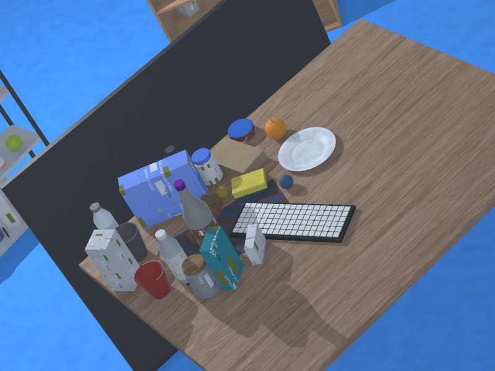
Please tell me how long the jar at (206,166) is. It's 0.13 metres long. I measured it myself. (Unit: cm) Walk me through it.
Physical size ≈ 13.0 cm (your figure)
Answer: 13.0 cm
